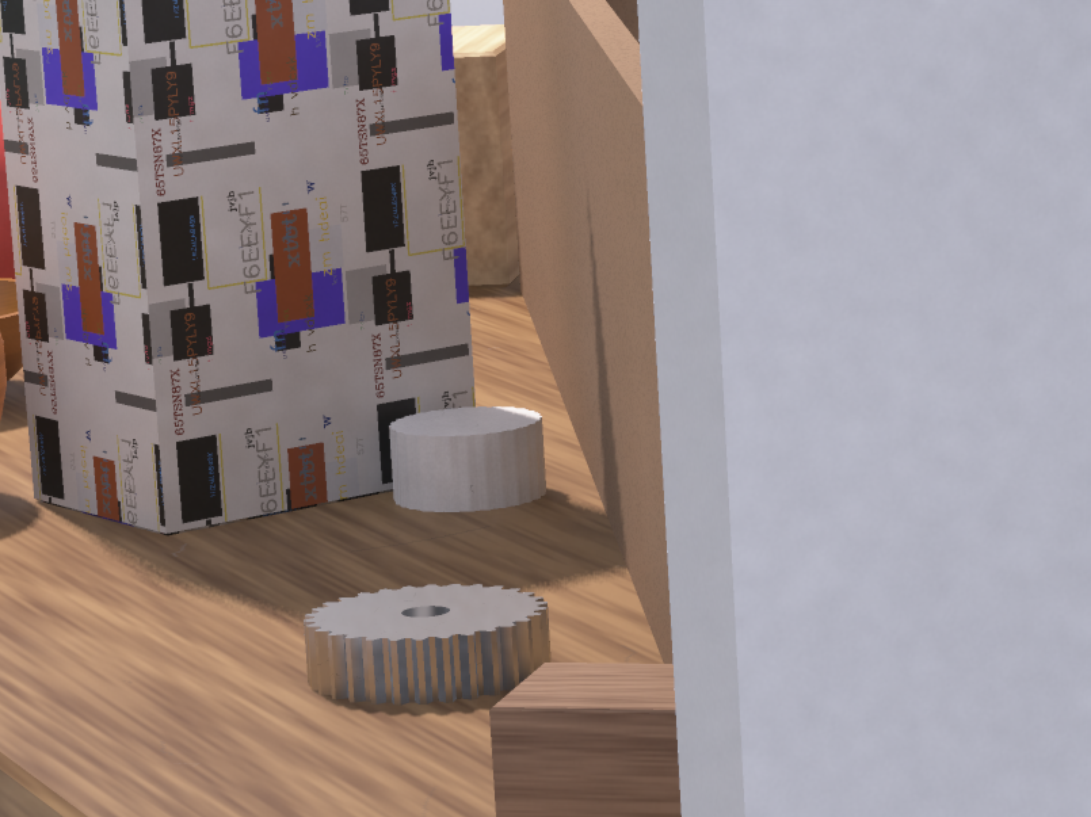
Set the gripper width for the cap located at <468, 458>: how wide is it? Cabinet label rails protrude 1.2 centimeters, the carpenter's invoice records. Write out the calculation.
Distance ≈ 120.4 cm
Opposite edges: (391, 464), (544, 454)
Span in the image = √((544 − 391)² + (464 − 454)²) = 153 px
Focal length ≈ 4940 px
Real span = distance × span in the image ÷ focal length = 120.4 × 153 ÷ 4940 = 3.7 cm
